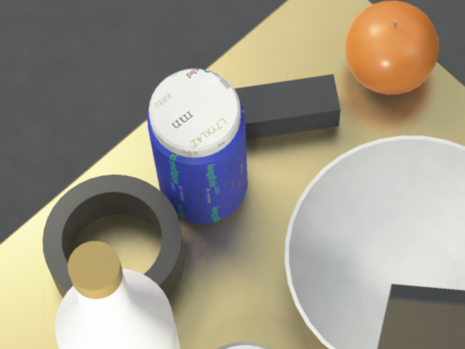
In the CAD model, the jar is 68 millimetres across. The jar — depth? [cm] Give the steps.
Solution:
Actual size: about 6.8 cm, as given
Edge pixels: (152, 149), (245, 143)
Size in the image = sqrt((245 - 152)^2 + (149 - 143)^2) = 93 px
Focal length: about 1500 px
Distance = focal length * actual size / size in the image = 1500 * 6.8 / 93 = 109.7 cm
